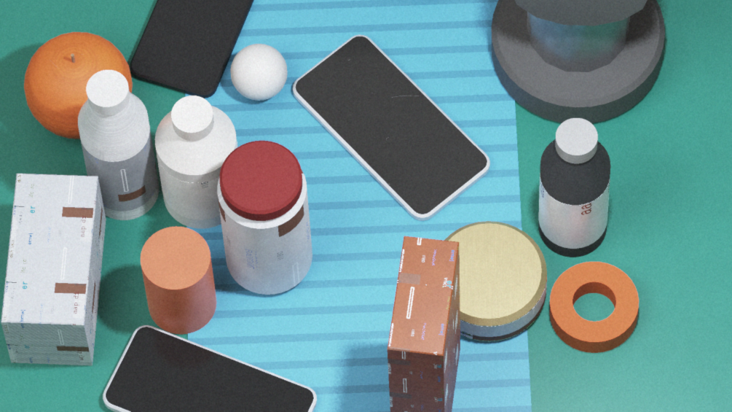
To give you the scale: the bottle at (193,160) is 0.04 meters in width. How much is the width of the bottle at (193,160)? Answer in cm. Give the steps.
Real size = 4.0 cm (given)
No estimate is needed, so the answer is 4.0 cm.
